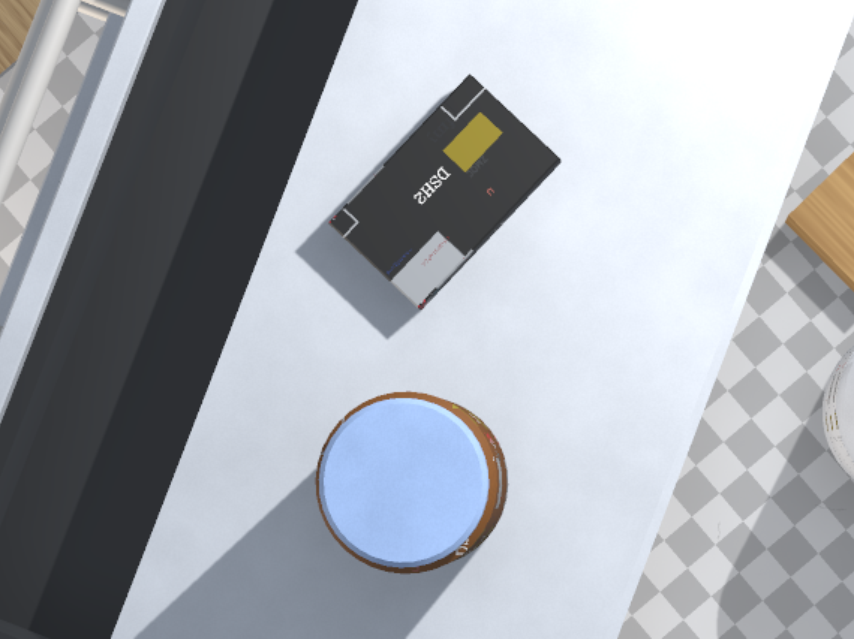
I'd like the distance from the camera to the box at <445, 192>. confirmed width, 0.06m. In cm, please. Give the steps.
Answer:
Physical size = 6.0 cm (from the question)
Endpoints: (399, 148), (490, 234)
Apparent size = √((490 - 399)² + (234 - 148)²) = 125 px
Focal length ≈ 4010 px
Depth = focal length × physical size / apparent size = 4010 × 6.0 / 125 = 192.5 cm
